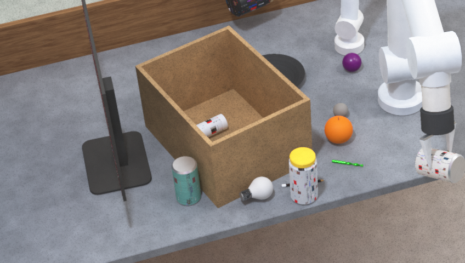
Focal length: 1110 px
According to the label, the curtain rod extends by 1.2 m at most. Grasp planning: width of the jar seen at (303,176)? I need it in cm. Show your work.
Depth ≈ 282.4 cm
Edge pixels: (290, 176), (317, 175)
Apparent size = √((317 - 290)² + (176 - 175)²) = 27 px
Actual size = depth · apparent size / focal length = 282.4 · 27 / 1110 = 6.9 cm
